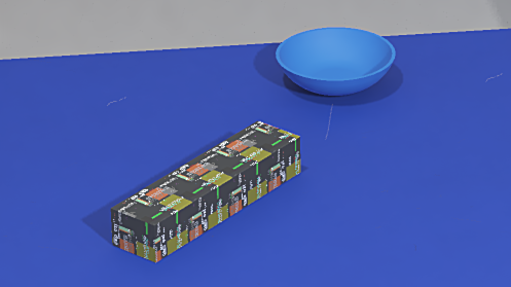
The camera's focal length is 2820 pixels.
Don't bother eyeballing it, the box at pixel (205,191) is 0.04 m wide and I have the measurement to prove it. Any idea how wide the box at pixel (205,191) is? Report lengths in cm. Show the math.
Physical size = 4.0 cm (given)
There's nothing to calculate: the width is 4.0 cm.
